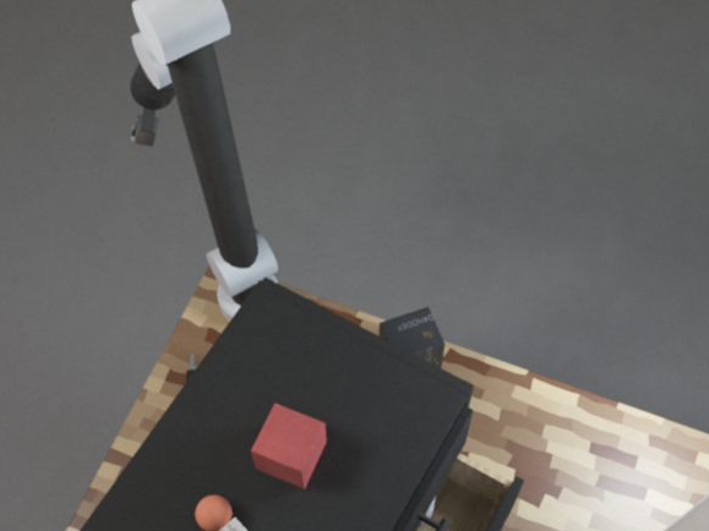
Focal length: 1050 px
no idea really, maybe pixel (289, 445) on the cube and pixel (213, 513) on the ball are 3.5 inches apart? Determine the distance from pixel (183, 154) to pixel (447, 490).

58.4 inches

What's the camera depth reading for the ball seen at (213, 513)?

43.9 inches

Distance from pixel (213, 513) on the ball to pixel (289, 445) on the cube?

4.2 inches

